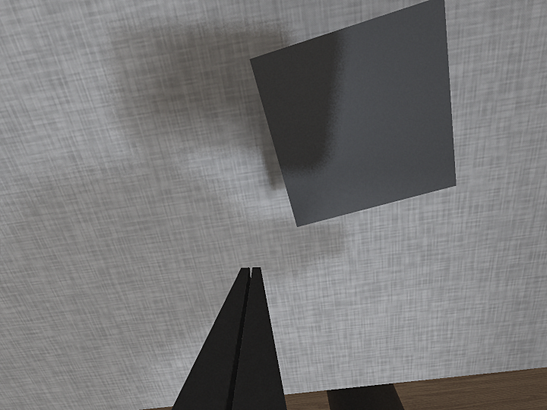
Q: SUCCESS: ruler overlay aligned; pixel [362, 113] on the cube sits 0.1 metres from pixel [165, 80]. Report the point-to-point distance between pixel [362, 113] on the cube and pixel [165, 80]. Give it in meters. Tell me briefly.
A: I get 0.1 metres.
